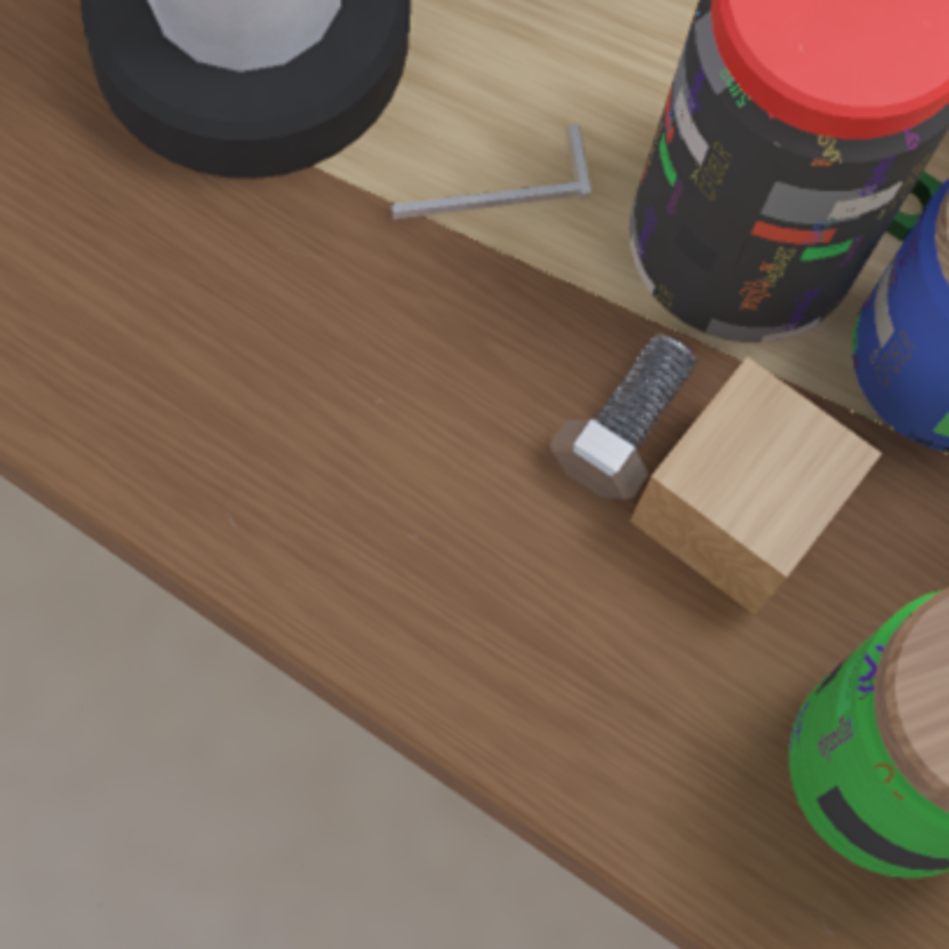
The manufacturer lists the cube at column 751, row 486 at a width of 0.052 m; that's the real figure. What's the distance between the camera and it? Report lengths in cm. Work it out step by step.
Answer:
Actual span: about 5.2 cm (from the question)
Opposite edges: (687, 434), (818, 535)
Apparent span = sqrt((818 - 687)^2 + (535 - 434)^2) = 165 px
Focal length: about 2080 px
Depth = focal length * actual span / apparent span = 2080 * 5.2 / 165 = 65.6 cm
